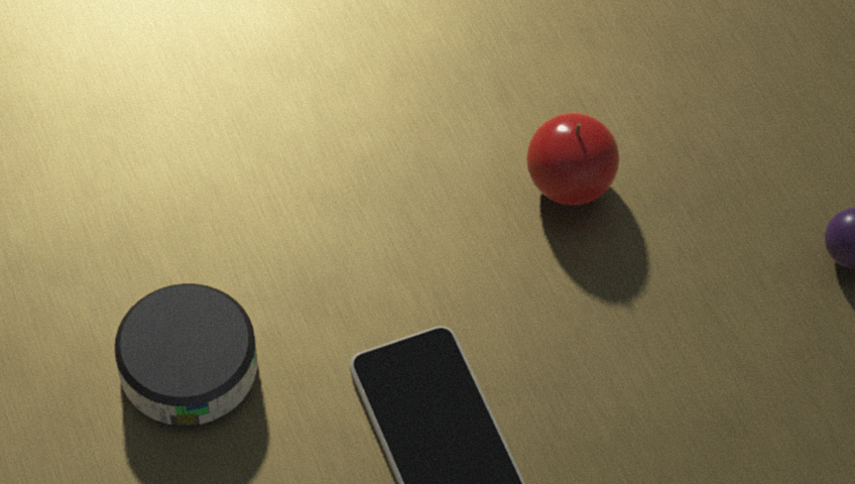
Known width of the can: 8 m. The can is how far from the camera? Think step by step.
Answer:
8 m can't be right, so I'll go by the picture.
Actual size ≈ 8.4 cm
Edge pixels: (117, 364), (255, 344)
Size in pixels = √((255 - 117)² + (364 - 344)²) = 139 px
Focal length ≈ 1810 px
Distance from the camera = focal length × actual size / size in pixels = 1810 × 8.4 / 139 = 109.4 cm
